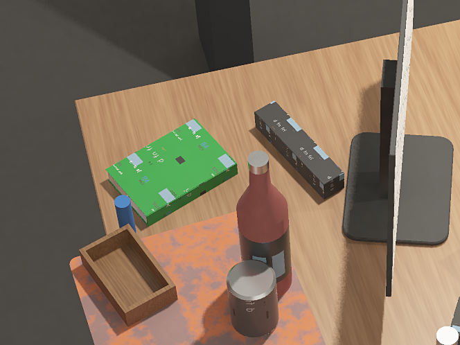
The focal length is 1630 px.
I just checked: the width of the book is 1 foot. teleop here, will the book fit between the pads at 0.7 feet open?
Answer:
No.
